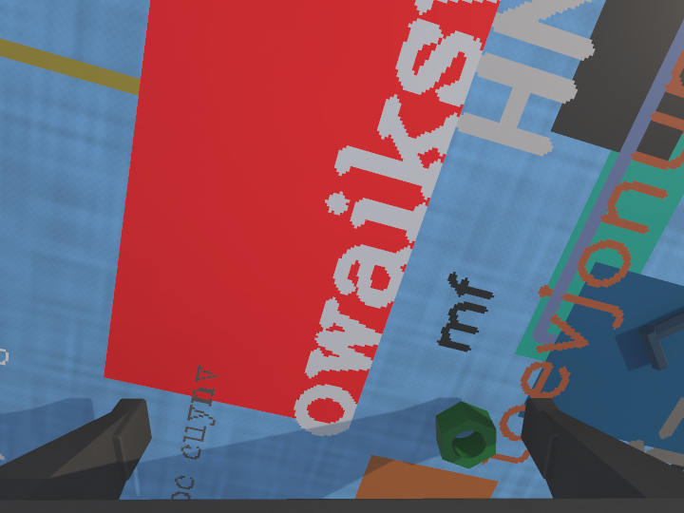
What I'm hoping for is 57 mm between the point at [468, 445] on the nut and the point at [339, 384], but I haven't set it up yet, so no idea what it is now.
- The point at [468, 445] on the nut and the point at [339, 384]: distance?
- 45 mm
